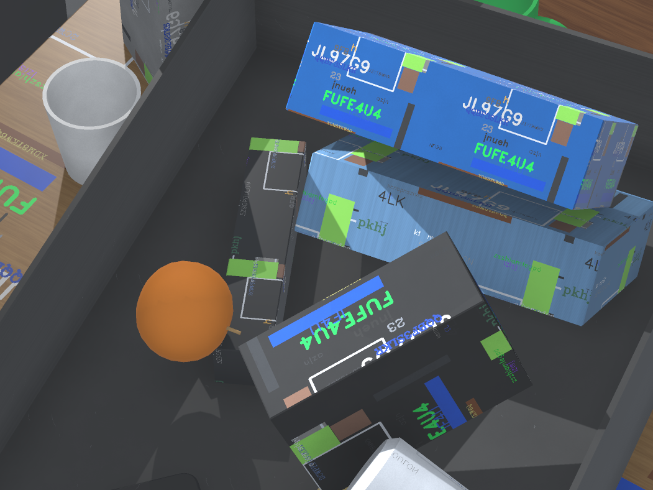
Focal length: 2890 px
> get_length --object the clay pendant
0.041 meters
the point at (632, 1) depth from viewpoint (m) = 2.57
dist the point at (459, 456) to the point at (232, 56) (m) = 0.39
